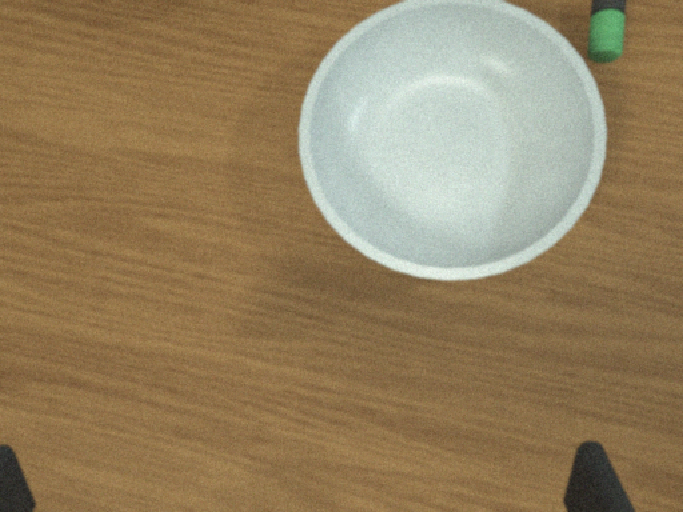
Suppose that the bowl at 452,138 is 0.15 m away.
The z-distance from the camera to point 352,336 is 0.147 m.
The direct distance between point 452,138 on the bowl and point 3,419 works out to 0.139 m.
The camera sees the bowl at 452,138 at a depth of 0.15 m.
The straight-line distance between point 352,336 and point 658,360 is 0.074 m.
